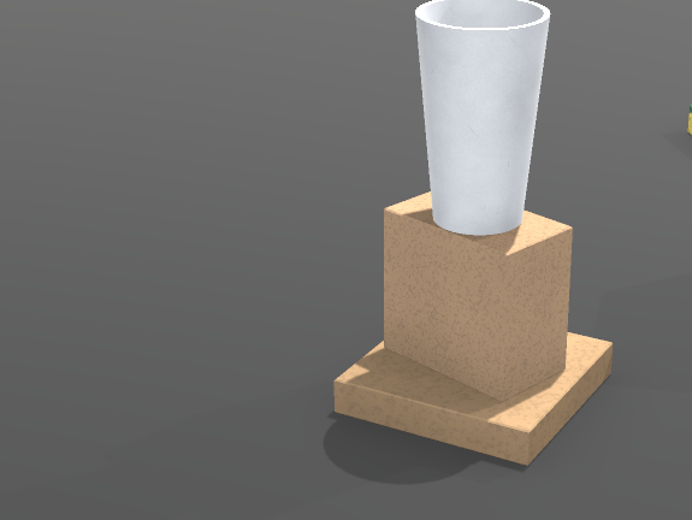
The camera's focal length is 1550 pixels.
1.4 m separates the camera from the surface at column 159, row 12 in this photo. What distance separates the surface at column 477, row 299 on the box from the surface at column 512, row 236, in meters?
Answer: Measured in 3D, the distance from the surface at column 477, row 299 on the box to the surface at column 512, row 236 is 0.032 m.
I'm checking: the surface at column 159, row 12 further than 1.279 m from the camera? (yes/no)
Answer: yes
